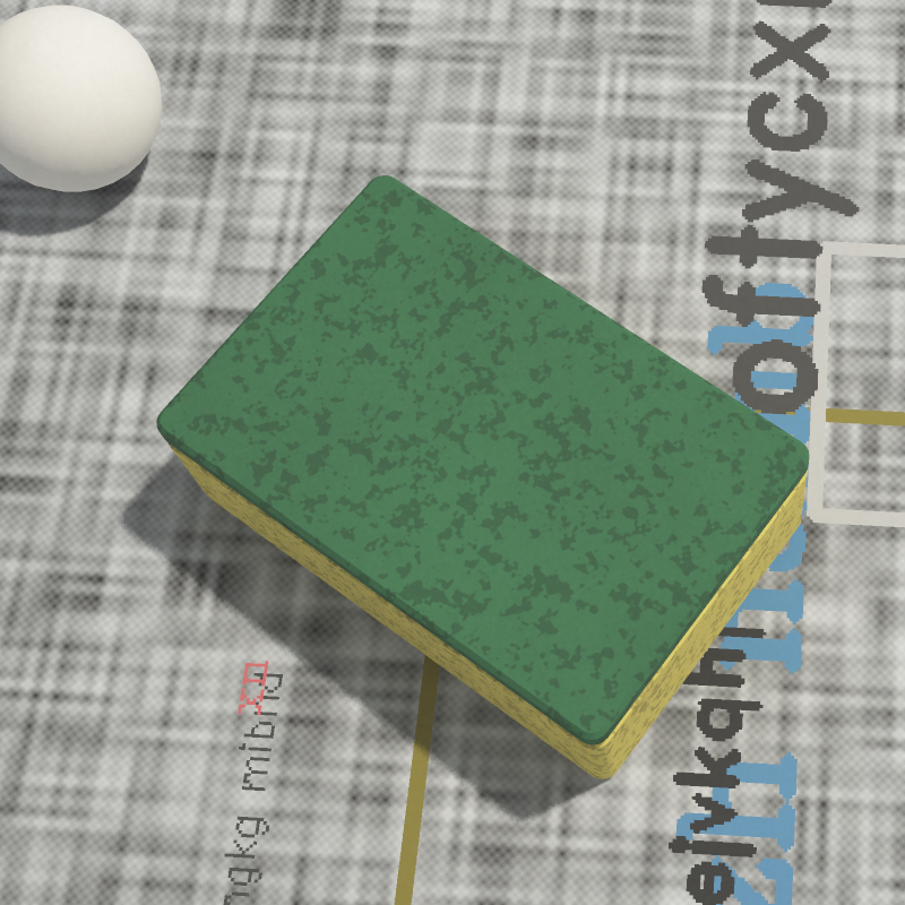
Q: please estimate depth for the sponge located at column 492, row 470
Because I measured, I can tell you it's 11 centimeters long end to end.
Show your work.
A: Physical size = 11.0 cm (given)
Edge pixels: (266, 296), (722, 628)
Size in pixels = √((722 - 266)² + (628 - 296)²) = 564 px
Focal length ≈ 1740 px
Depth = focal length · physical size / size in pixels = 1740 · 11.0 / 564 = 33.9 cm
